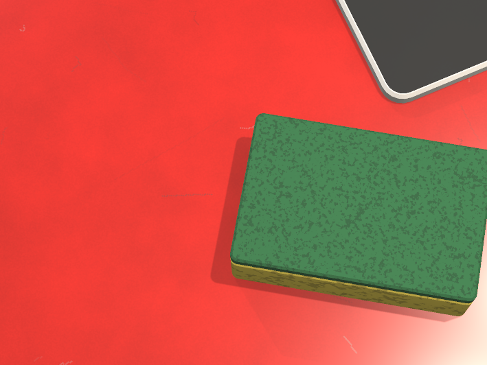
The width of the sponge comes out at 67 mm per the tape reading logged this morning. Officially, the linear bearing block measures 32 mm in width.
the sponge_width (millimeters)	67
